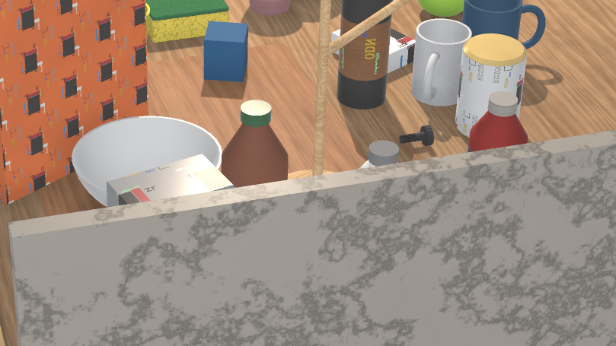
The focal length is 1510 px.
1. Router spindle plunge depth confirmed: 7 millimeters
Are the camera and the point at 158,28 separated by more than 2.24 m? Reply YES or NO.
NO
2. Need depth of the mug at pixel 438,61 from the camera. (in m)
1.8 m
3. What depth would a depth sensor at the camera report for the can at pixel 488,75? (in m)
1.72 m
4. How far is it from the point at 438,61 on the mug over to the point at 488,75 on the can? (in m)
0.1 m
